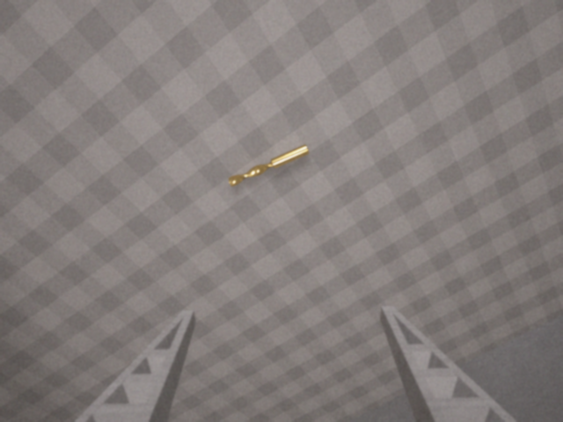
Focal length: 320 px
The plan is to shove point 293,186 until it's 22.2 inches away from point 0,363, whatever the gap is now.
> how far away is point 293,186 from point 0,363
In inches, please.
17.1
